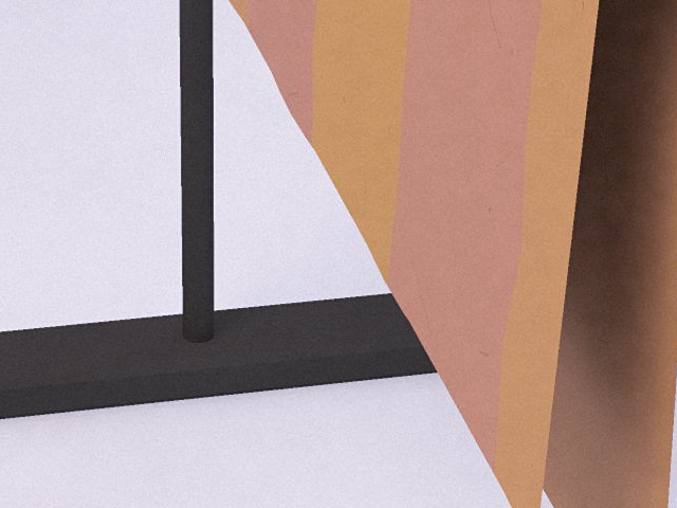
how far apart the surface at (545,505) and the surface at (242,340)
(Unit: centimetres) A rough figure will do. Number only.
10
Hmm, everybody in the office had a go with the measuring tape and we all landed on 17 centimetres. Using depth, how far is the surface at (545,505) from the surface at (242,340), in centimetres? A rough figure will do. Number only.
17
